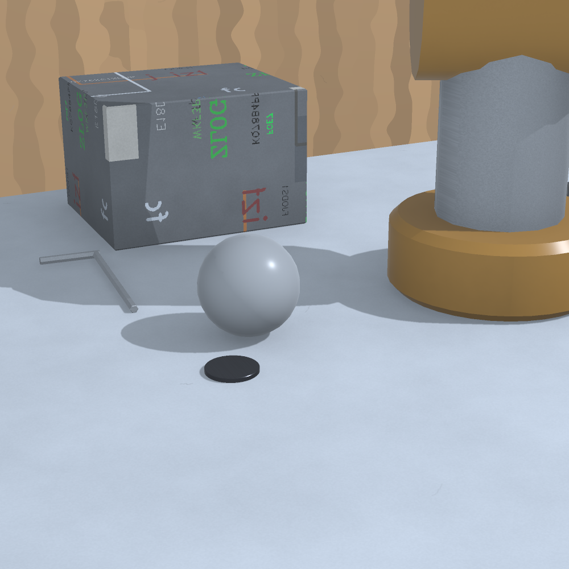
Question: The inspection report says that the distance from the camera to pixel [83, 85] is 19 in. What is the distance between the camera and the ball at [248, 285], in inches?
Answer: 14.1 in.

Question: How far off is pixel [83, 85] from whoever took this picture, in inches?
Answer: 19 in.

